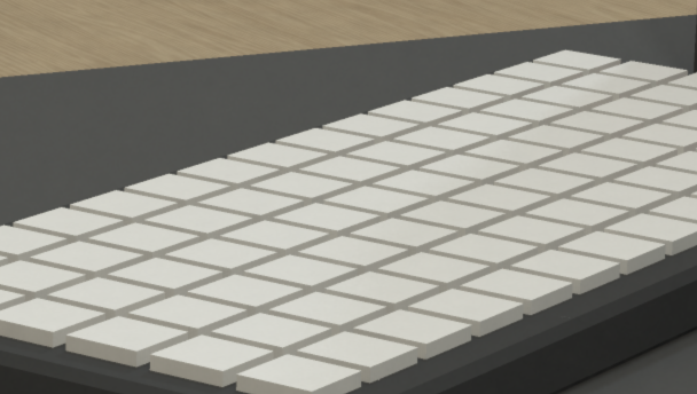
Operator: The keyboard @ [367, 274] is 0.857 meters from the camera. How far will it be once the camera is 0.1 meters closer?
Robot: 0.757 meters
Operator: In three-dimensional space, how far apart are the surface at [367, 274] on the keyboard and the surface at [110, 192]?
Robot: 0.093 meters
